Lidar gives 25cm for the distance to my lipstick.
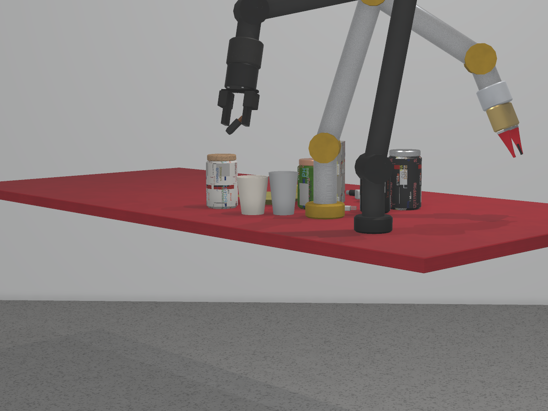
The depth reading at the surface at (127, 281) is 517cm.
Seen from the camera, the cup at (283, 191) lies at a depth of 244cm.
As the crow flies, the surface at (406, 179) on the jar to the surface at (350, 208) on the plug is 16cm.
